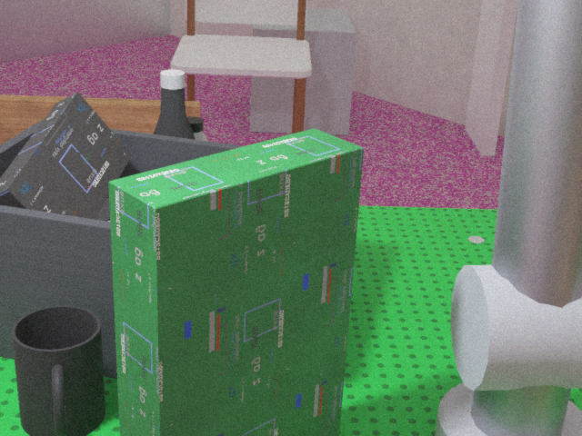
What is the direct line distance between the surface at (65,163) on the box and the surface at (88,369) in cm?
~25.3 centimetres
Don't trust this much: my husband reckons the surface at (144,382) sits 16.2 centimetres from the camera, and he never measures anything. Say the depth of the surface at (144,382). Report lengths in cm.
~63.3 centimetres
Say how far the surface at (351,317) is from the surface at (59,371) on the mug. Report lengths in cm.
~38.1 centimetres
